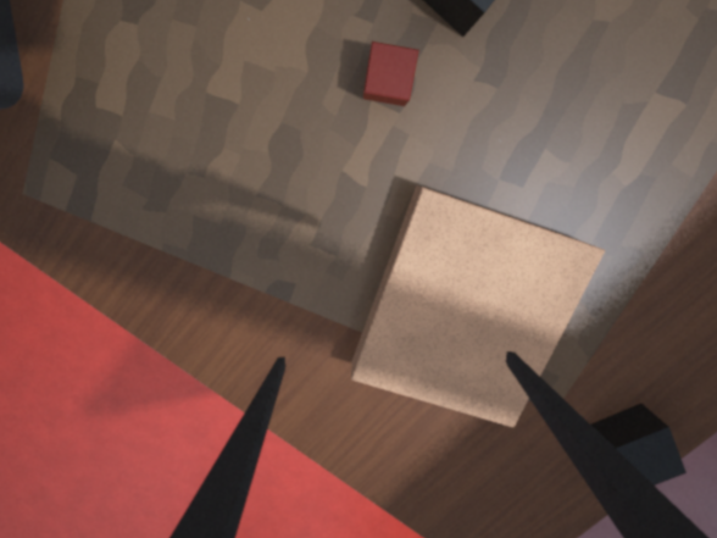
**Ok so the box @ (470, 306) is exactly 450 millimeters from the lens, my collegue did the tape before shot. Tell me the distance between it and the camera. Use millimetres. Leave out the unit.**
450

